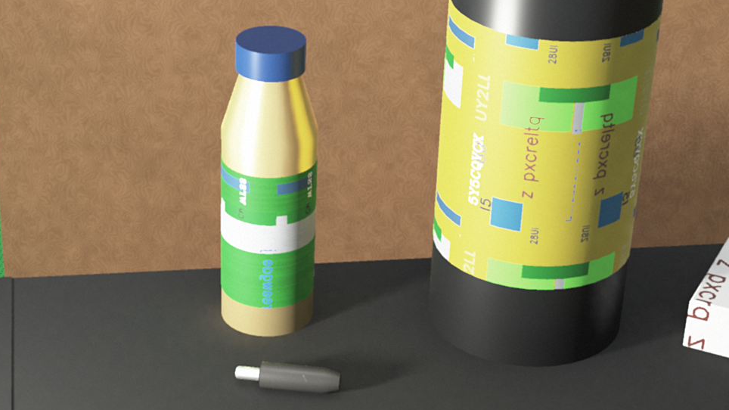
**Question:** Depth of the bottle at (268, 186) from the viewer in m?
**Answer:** around 0.798 metres

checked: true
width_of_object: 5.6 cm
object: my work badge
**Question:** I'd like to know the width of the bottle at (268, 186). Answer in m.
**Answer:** around 0.042 metres

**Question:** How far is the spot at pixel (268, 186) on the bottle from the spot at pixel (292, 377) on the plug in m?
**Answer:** around 0.083 metres

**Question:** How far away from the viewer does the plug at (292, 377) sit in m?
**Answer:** around 0.794 metres

